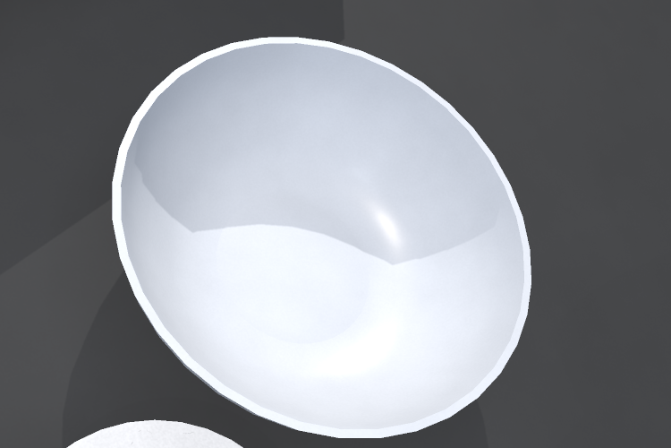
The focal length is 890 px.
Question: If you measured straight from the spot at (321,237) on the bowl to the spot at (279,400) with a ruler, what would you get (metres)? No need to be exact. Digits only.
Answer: 0.08

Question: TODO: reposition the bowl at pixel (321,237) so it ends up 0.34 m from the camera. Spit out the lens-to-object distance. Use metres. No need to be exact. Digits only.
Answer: 0.37

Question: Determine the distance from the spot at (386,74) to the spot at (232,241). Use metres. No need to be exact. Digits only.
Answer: 0.09

